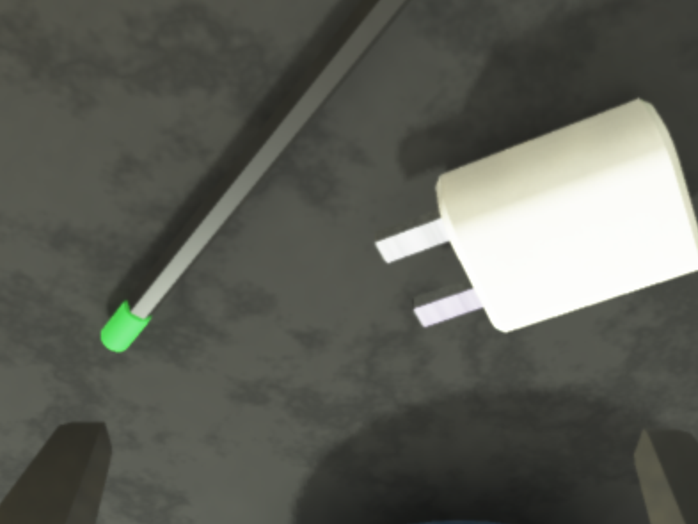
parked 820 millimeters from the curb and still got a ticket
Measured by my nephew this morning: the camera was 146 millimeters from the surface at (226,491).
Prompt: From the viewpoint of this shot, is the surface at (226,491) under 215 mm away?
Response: yes

